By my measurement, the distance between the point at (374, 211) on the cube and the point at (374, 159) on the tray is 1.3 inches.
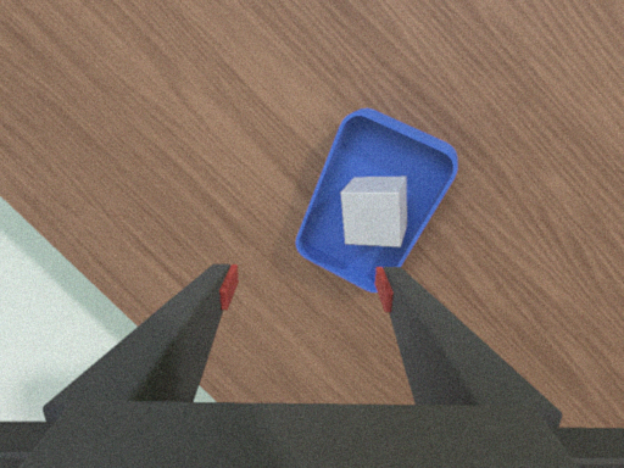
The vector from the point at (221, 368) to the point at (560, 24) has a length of 12.2 inches.
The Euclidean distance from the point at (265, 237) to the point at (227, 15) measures 4.9 inches.
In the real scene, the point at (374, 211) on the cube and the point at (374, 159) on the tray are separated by 1.3 inches, point to point.
